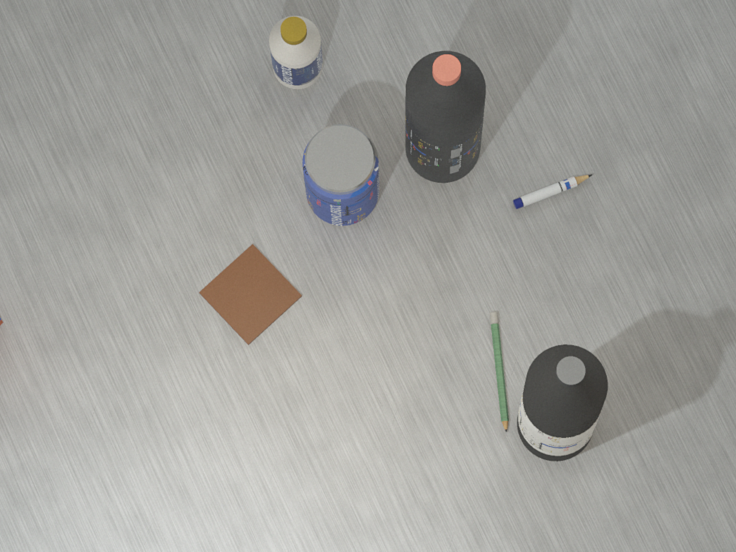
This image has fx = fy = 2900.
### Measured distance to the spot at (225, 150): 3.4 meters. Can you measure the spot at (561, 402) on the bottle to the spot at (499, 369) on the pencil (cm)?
28cm

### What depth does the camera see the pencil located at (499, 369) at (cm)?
333cm

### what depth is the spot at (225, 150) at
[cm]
340cm

